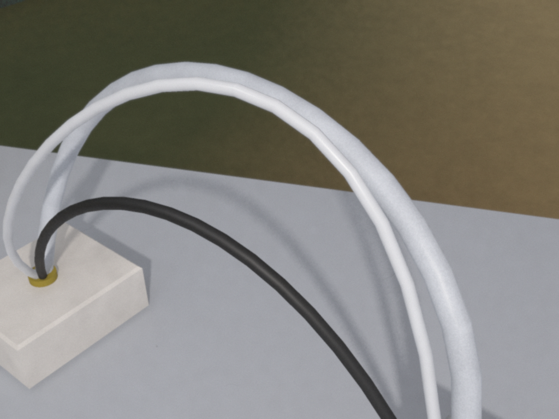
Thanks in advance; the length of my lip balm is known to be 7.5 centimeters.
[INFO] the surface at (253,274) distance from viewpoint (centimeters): 59
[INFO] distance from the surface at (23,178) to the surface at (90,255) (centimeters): 15
